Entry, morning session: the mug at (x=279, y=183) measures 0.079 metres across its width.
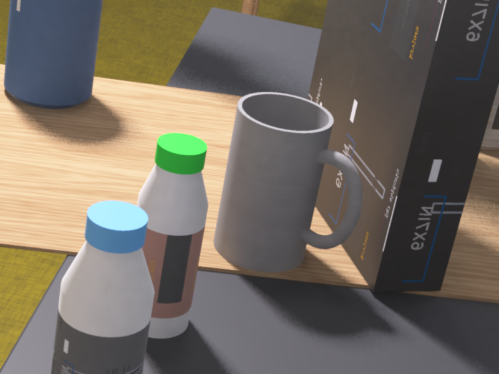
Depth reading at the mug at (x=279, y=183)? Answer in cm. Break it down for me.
Real size ≈ 7.9 cm (as stated)
Edge pixels: (225, 174), (362, 198)
Size in pixels = √((362 - 225)² + (198 - 174)²) = 139 px
Focal length ≈ 1170 px
Depth = focal length · real size / size in pixels = 1170 · 7.9 / 139 = 66.5 cm
